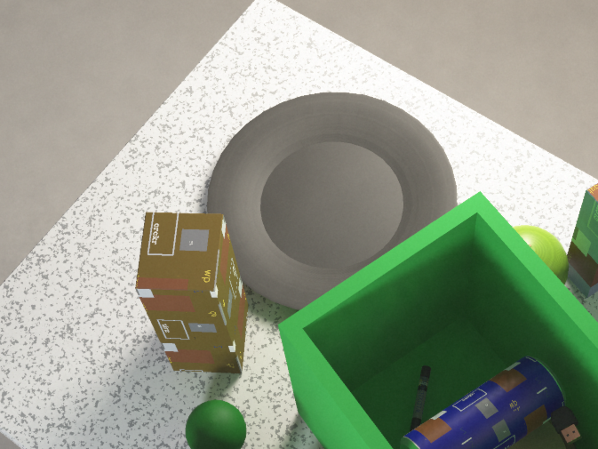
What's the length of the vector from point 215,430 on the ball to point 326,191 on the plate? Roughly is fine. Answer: 29cm
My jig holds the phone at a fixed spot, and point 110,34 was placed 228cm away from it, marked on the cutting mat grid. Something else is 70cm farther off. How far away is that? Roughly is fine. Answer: Going by the figure you gave, it's 298cm.
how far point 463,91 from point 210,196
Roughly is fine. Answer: 104cm
